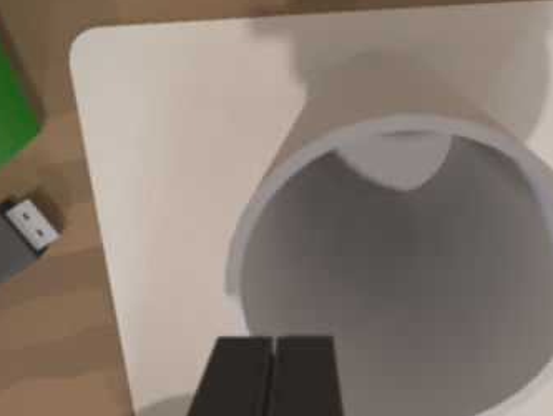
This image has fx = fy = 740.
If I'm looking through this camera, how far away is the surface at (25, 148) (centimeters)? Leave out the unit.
25.5
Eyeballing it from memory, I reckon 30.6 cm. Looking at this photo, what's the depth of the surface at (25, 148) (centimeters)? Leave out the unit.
25.5
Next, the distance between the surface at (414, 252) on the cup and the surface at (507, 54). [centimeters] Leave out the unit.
7
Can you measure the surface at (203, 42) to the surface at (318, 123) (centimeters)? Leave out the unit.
9.5
